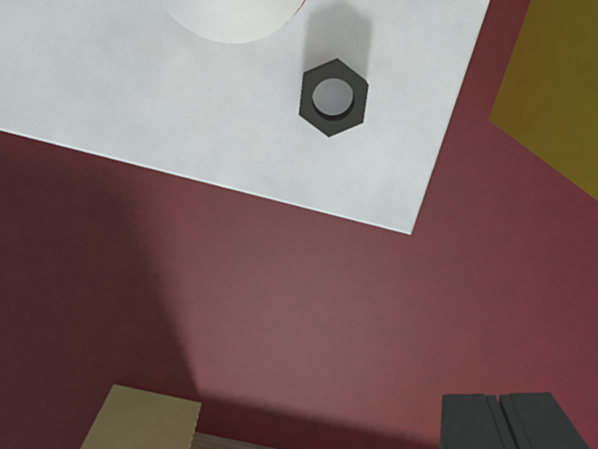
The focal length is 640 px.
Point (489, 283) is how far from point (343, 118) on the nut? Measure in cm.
roughly 110.3 cm
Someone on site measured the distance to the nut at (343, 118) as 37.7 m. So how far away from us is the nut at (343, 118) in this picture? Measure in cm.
That 37.7 m doesn't fit this picture. I'd estimate 37.7 cm.
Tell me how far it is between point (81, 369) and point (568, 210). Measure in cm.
roughly 112.9 cm
